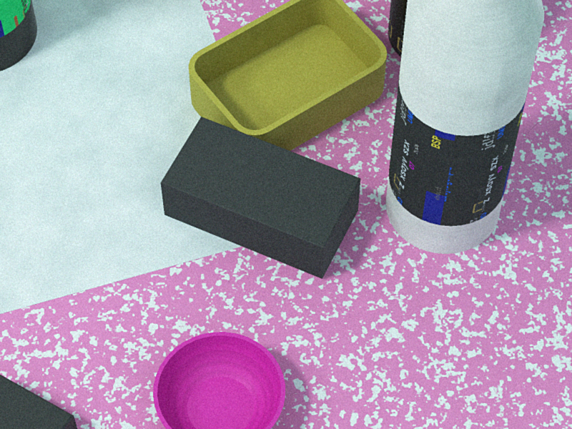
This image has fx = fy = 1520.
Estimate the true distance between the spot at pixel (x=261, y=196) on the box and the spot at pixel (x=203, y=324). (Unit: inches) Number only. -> 4.1
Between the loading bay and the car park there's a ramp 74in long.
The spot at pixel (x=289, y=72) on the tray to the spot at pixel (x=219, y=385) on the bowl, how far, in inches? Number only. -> 11.2
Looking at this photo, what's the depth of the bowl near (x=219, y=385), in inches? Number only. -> 42.7
